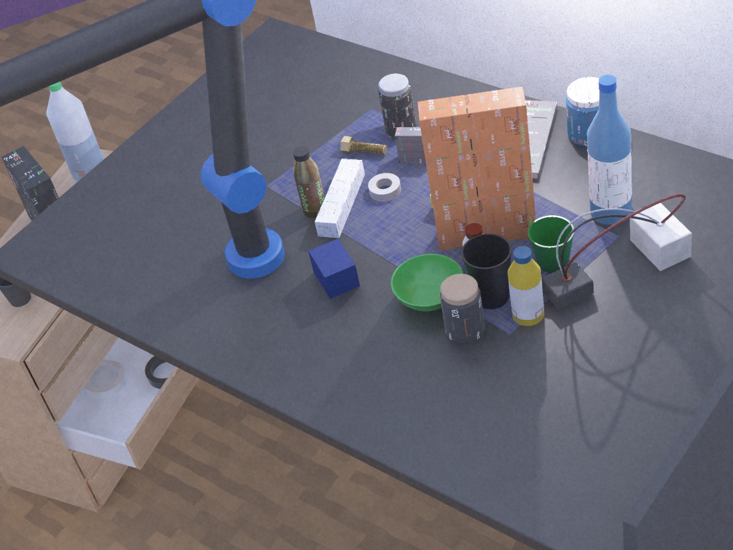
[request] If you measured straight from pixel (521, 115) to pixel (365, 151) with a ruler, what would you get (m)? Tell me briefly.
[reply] That's roughly 0.51 m.
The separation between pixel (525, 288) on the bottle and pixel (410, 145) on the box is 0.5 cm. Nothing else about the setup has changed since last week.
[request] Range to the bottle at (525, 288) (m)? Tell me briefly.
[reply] Depth: 2.16 m.
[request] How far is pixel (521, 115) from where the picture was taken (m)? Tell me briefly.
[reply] Its depth is about 2.17 m.
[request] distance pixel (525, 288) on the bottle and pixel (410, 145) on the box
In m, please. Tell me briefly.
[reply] Roughly 0.5 m. The 0.5 cm figure must have the wrong number or unit.
